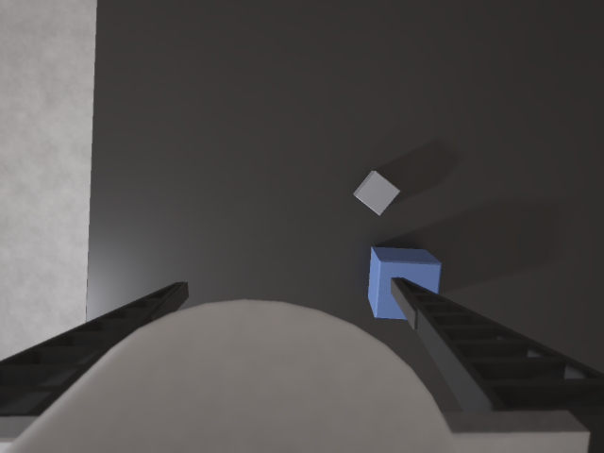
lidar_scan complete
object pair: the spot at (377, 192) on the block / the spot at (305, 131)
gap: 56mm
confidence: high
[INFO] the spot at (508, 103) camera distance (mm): 199
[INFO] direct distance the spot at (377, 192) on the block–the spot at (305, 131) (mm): 56
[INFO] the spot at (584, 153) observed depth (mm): 200
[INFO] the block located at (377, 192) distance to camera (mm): 194
